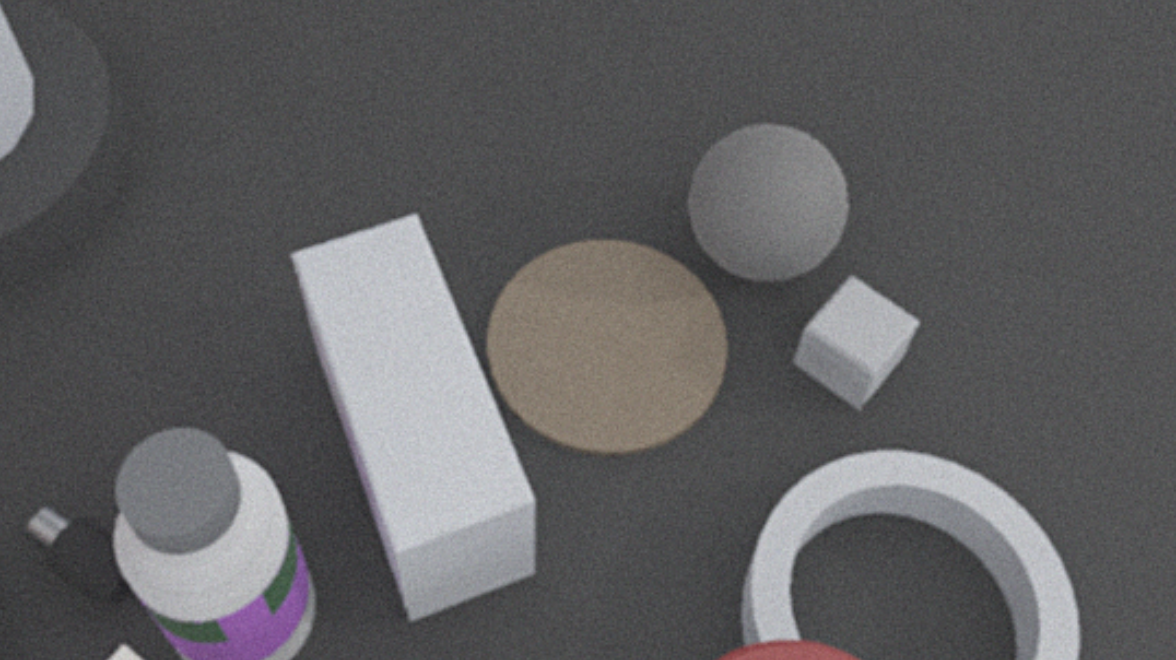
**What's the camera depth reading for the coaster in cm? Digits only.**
49

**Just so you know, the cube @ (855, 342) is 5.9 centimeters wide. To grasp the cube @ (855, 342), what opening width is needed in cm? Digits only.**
5.9

